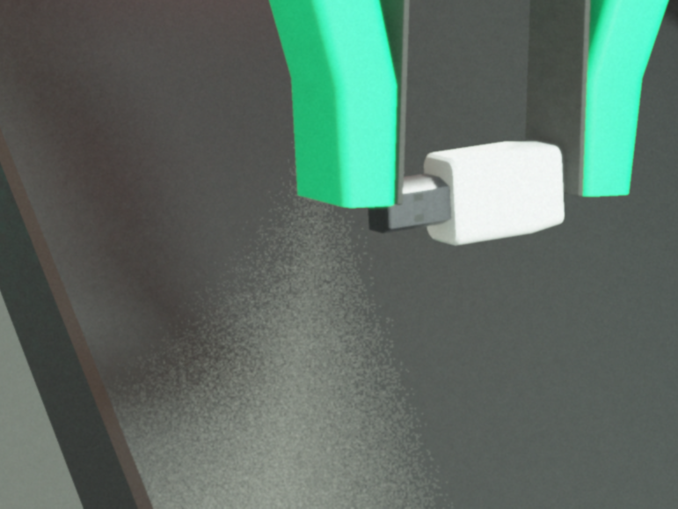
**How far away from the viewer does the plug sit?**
About 76.3 centimeters

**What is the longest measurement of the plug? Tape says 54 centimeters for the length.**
Roughly 3.4 centimeters. The 54 centimeters figure must have the wrong number or unit.

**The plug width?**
About 1.6 centimeters

